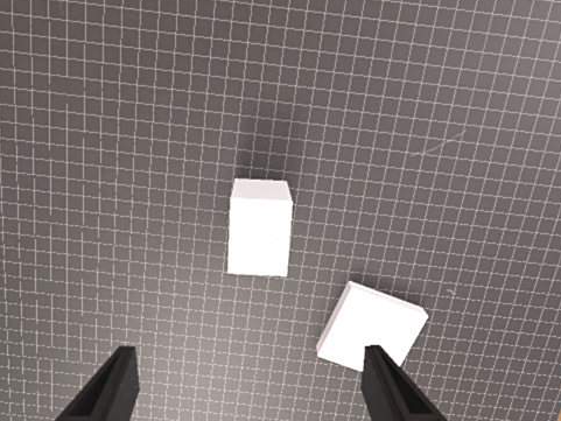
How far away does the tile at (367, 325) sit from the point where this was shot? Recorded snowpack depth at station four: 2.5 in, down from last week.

Around 9.8 in.

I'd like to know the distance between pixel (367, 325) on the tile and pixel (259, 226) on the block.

Somewhere around 3.8 in.

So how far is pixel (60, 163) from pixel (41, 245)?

About 1.9 in, straight-line.

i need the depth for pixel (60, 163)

Roughly 8.7 in from the viewpoint.

